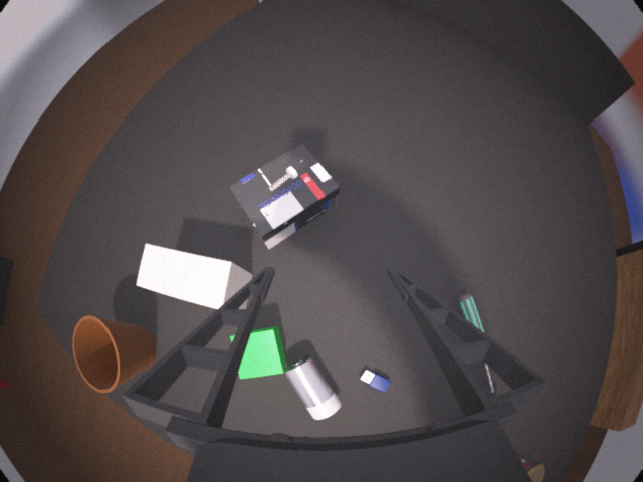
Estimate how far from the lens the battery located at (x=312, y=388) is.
201 millimetres
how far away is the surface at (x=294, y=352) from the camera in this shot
239 millimetres
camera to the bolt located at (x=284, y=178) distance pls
225 millimetres
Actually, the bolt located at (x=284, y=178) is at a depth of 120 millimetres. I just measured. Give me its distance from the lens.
120 millimetres
